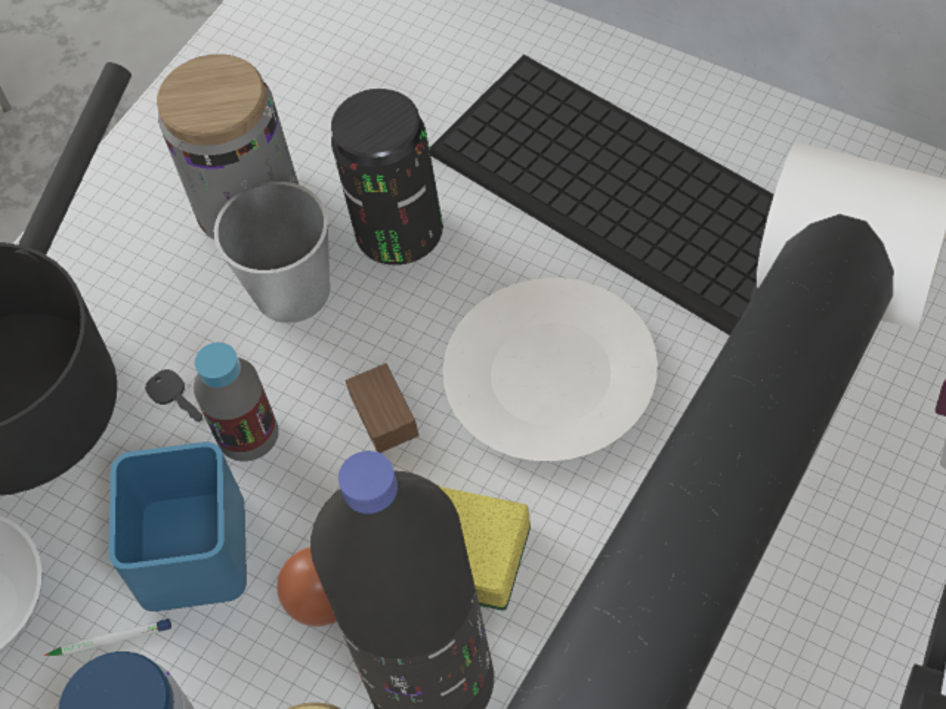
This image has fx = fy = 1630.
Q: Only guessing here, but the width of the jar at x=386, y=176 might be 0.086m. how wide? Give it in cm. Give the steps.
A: Distance from the camera ≈ 124.7 cm
Endpoints: (343, 187), (432, 165)
Span in the image = sqrt((432 - 343)^2 + (187 - 165)^2) = 92 px
True span = distance from the camera * span in the image / focal length = 124.7 * 92 / 1630 = 7.0 cm
